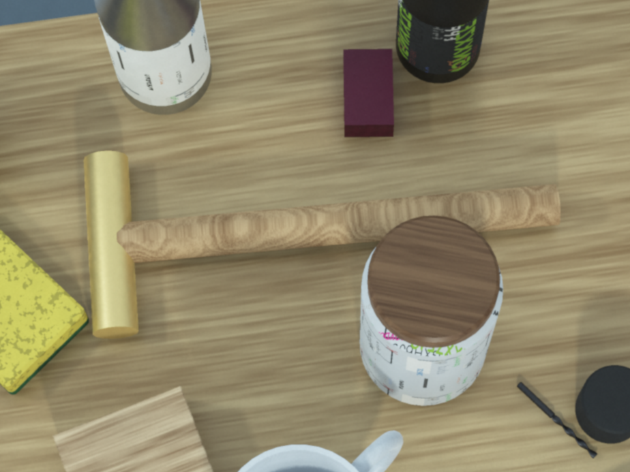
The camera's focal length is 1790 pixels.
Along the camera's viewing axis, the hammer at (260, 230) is 42 inches out.
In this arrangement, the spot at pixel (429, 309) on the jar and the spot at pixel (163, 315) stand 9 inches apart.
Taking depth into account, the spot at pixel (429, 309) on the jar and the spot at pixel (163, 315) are 9 inches apart.
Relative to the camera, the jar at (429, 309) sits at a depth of 39 inches.
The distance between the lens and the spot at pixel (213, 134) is 47 inches.
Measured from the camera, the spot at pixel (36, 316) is 44 inches away.
